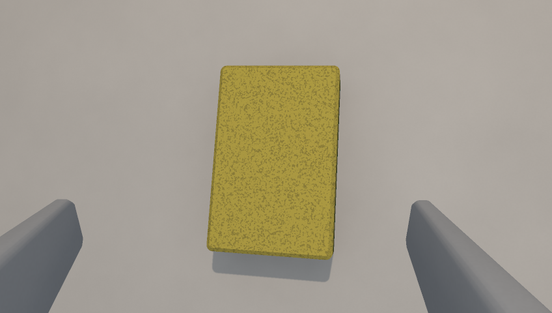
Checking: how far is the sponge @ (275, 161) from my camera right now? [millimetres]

219 mm.

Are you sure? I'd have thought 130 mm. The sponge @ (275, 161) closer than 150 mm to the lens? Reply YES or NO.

NO.

